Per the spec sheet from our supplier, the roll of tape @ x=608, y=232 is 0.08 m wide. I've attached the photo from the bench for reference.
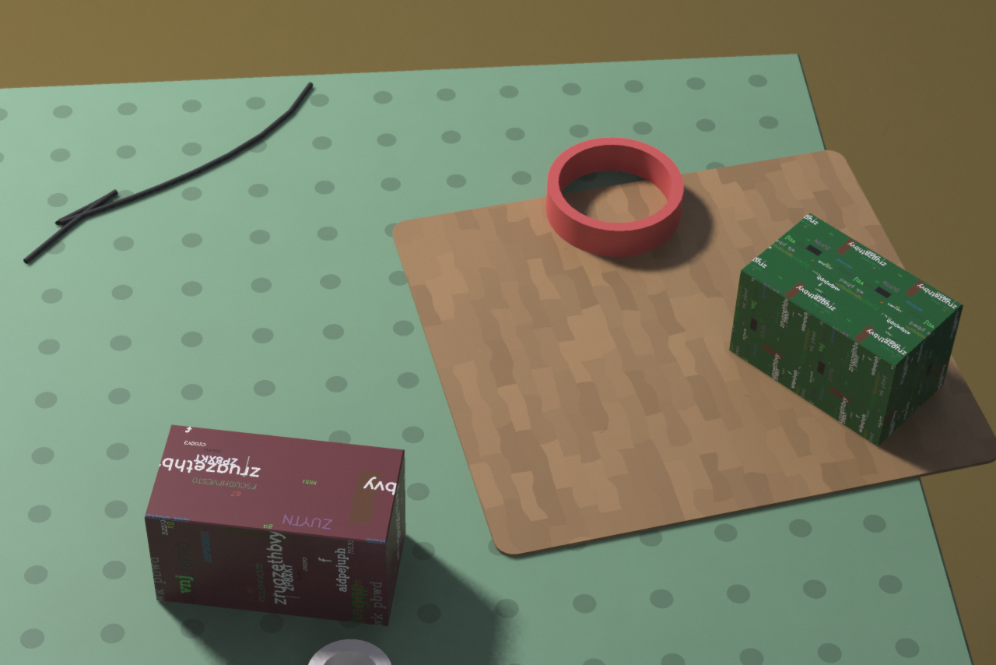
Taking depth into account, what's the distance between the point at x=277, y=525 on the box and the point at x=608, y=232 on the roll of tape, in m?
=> 0.31 m
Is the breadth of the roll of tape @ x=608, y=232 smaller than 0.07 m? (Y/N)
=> N
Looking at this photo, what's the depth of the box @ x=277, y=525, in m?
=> 1.09 m
